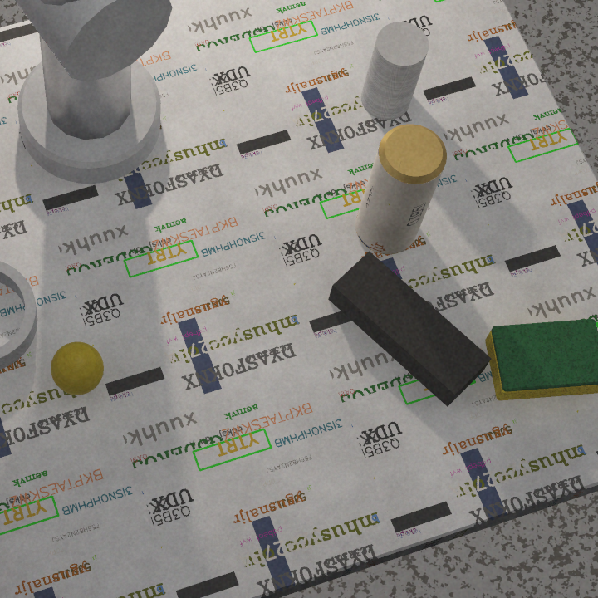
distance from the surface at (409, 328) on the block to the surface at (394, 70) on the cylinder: 22 cm
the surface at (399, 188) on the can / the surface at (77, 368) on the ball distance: 28.9 cm
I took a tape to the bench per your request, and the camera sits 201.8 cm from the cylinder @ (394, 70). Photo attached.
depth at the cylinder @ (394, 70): 201.8 cm
